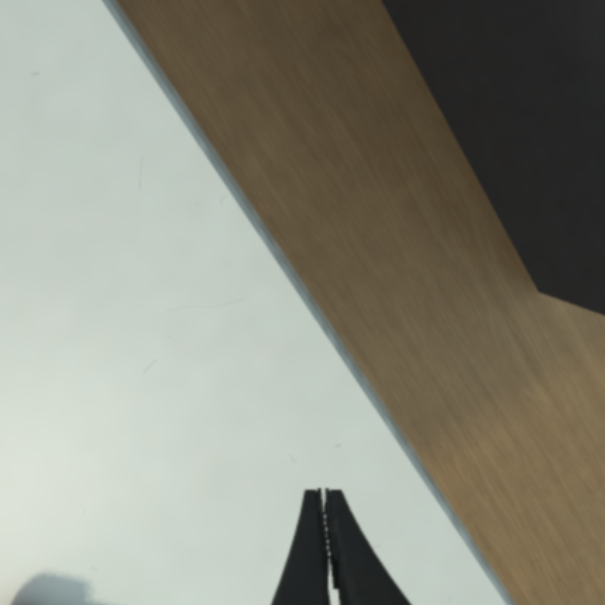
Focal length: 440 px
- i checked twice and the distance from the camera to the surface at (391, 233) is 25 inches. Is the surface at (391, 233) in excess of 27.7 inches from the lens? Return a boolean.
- False
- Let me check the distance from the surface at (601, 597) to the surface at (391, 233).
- 29.6 inches.
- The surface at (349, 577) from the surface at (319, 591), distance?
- 0.3 inches.
